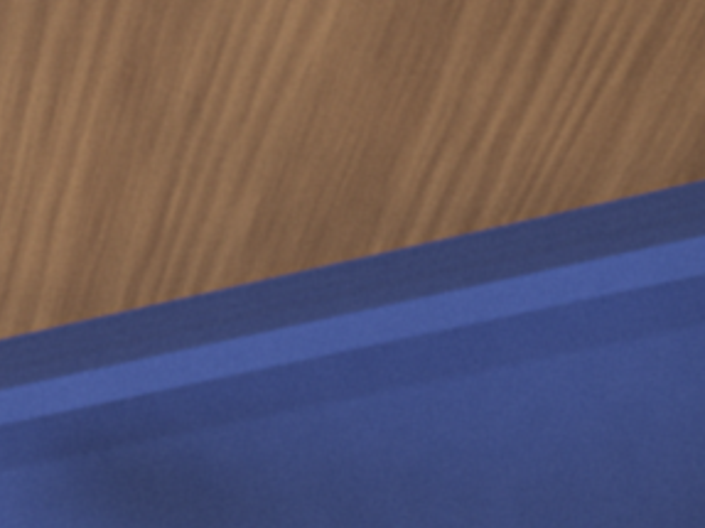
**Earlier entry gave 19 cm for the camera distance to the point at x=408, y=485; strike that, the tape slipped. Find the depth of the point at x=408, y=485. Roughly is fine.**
16 cm

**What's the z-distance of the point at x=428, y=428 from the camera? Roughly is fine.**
15 cm

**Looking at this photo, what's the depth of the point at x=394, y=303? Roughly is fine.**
13 cm

